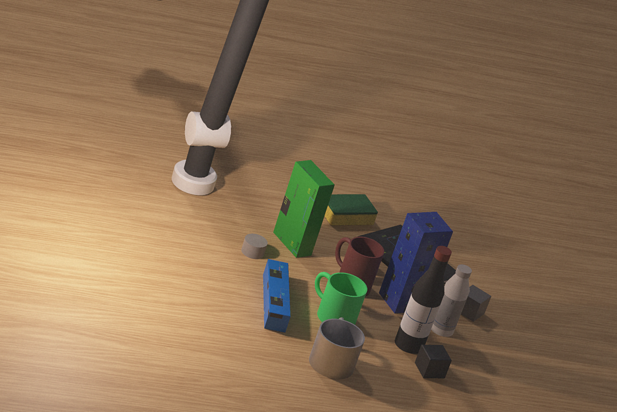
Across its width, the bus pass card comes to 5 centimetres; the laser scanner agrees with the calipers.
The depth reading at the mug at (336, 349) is 354 centimetres.
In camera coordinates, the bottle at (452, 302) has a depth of 376 centimetres.
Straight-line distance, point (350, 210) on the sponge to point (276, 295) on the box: 42 centimetres.
